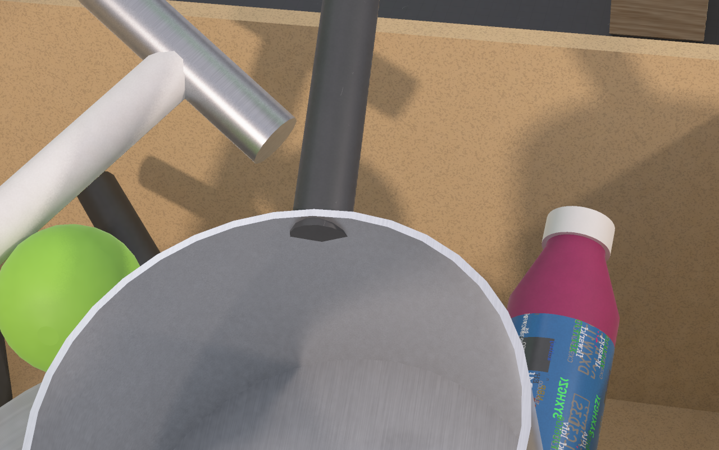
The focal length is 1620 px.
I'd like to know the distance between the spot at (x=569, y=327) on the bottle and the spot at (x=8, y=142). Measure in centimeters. approx. 35.9 centimetres
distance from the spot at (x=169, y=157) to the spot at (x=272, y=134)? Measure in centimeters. approx. 16.6 centimetres
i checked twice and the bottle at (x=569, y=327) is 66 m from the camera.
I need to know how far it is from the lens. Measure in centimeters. It looks closer to 65.9 centimetres, so I'd double-check that 66 m.
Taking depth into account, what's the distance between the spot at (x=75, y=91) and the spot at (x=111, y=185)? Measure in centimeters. approx. 6.1 centimetres
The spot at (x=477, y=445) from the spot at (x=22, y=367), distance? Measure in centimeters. approx. 39.5 centimetres
